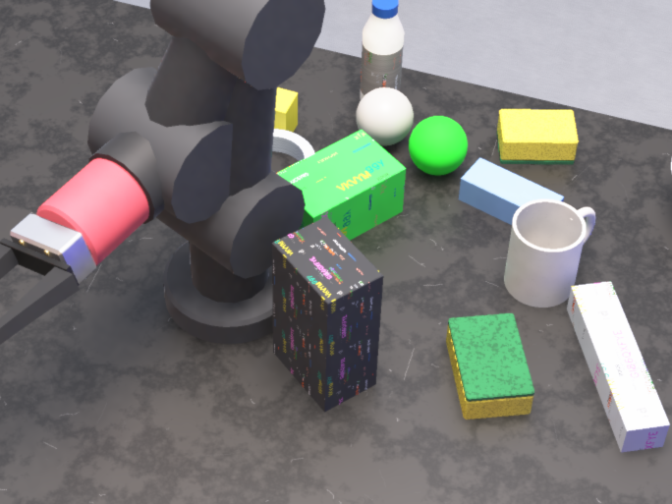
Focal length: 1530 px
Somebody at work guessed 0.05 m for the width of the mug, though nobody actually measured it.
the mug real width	0.07 m
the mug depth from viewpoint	1.58 m
